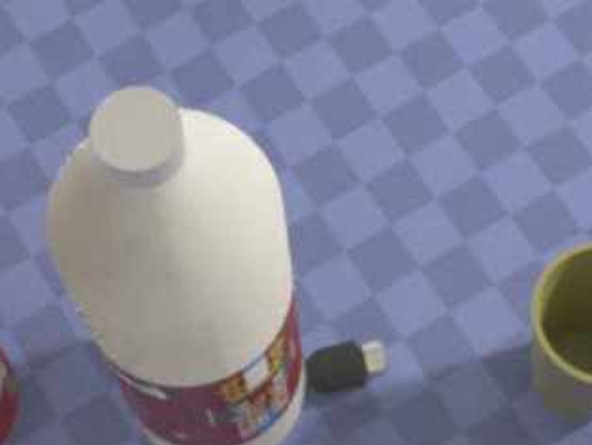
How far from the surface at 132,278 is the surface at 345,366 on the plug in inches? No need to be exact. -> 10 in.
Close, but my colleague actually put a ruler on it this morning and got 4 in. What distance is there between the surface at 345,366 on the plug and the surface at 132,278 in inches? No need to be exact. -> 4 in.
